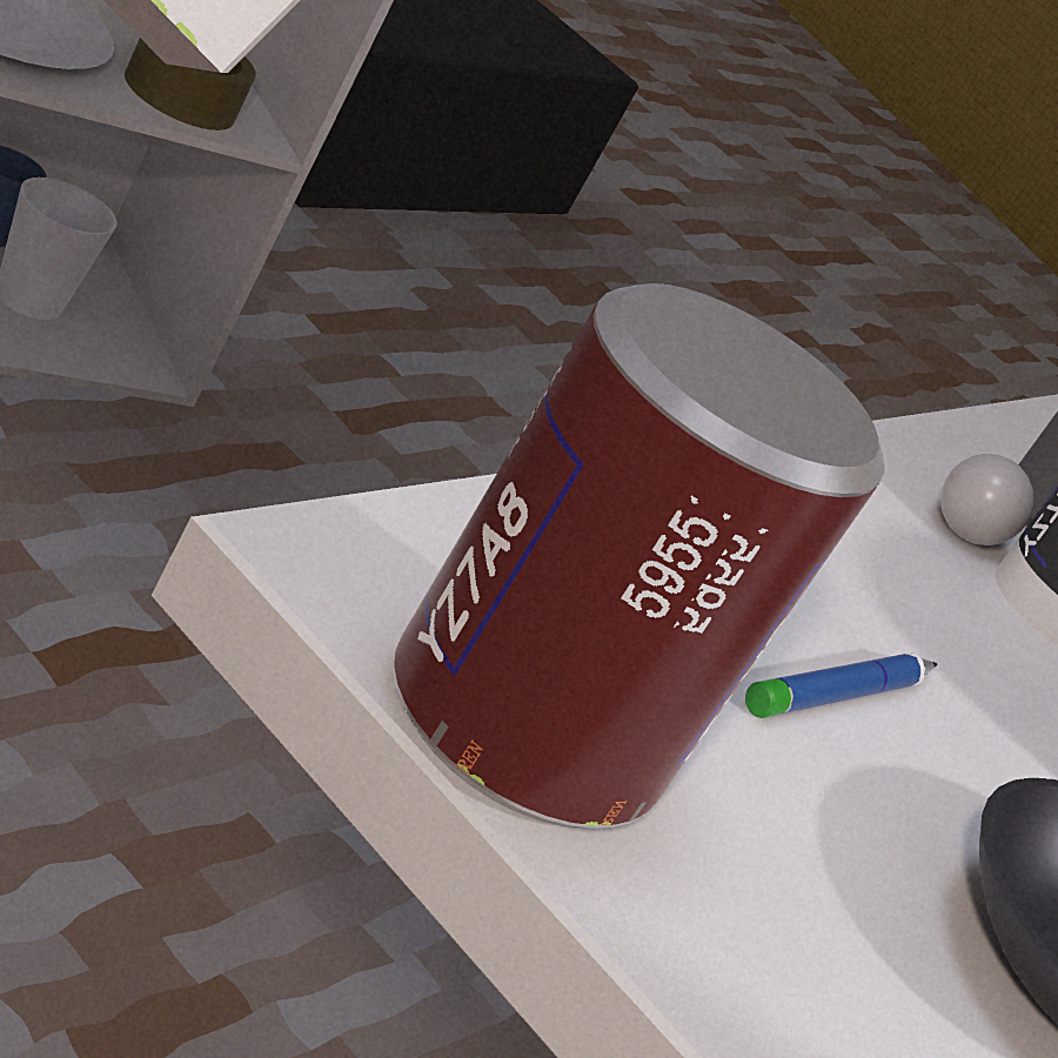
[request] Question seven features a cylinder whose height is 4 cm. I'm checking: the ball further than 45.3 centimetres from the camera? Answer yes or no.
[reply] yes
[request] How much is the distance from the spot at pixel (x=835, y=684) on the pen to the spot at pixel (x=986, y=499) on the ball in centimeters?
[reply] roughly 16.4 centimetres
